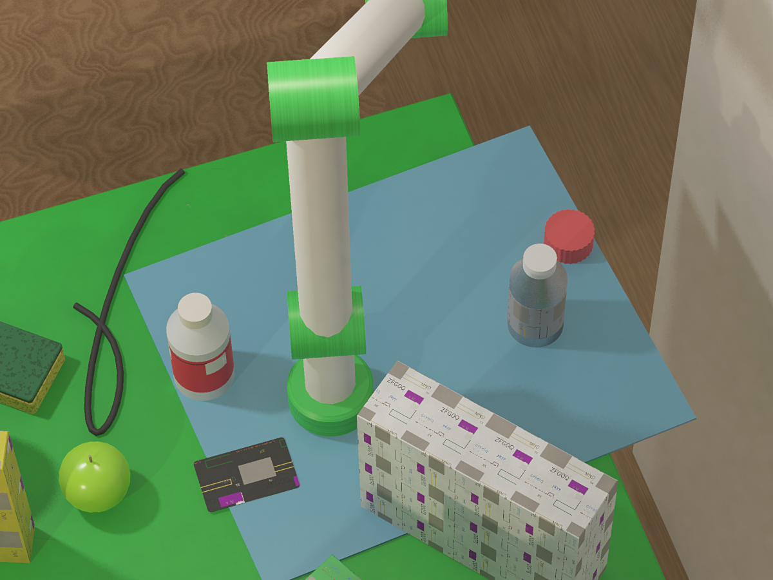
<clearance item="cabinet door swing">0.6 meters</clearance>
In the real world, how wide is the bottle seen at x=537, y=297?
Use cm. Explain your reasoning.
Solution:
Depth ≈ 238.5 cm
Edges: (509, 293), (565, 297)
Span in pixels = √((565 − 509)² + (297 − 293)²) = 56 px
Focal length ≈ 2630 px
Real span = depth × span in pixels / focal length = 238.5 × 56 / 2630 = 5.1 cm
